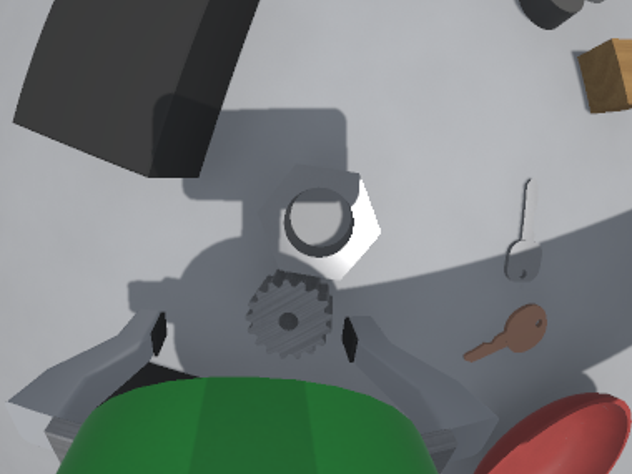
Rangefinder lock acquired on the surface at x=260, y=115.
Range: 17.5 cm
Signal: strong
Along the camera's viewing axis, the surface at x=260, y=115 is 17.5 cm out.
